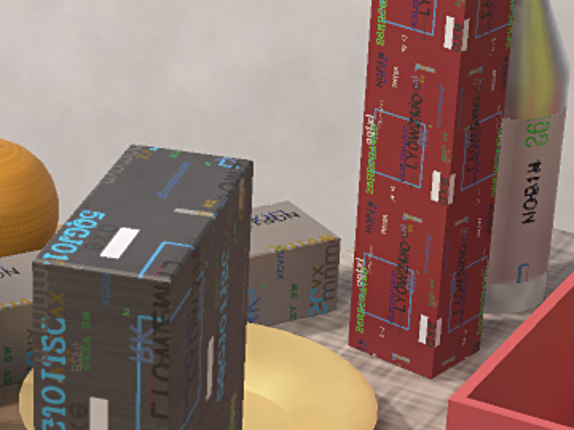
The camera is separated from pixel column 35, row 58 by 131 cm.
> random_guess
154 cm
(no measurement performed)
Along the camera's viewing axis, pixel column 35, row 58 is 131 cm out.
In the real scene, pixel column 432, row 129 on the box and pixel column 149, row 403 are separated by 30 cm, point to point.
